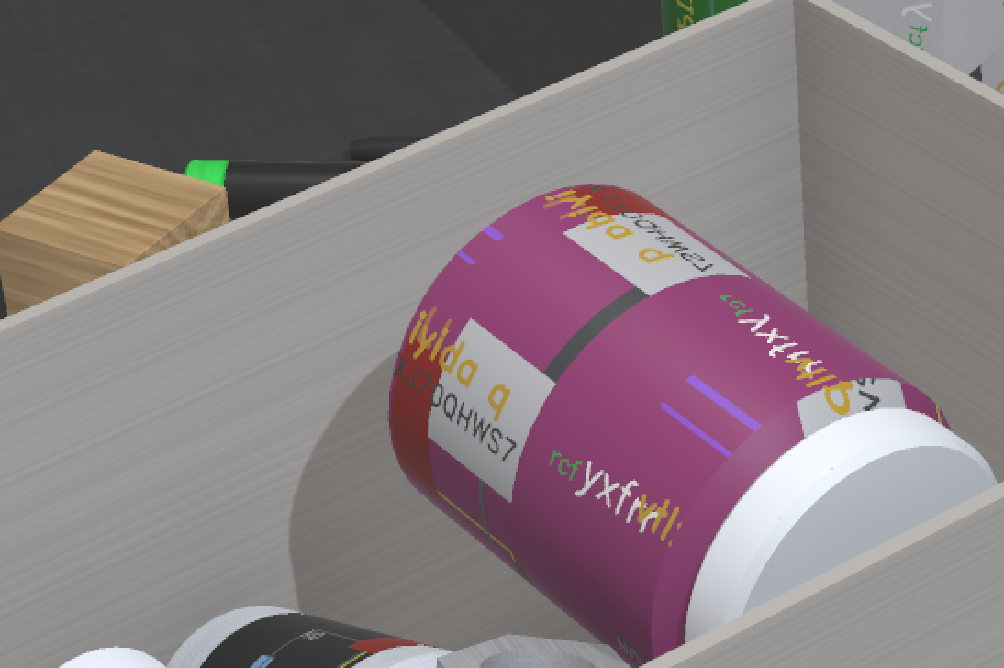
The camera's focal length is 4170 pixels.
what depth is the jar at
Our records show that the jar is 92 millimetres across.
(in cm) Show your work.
Actual size ~ 9.2 cm (as stated)
Edge pixels: (541, 593), (785, 297)
Size in the image = sqrt((785 - 541)**2 + (593 - 297)**2) = 384 px
Distance = focal length * actual size / size in the image = 4170 * 9.2 / 384 = 99.9 cm
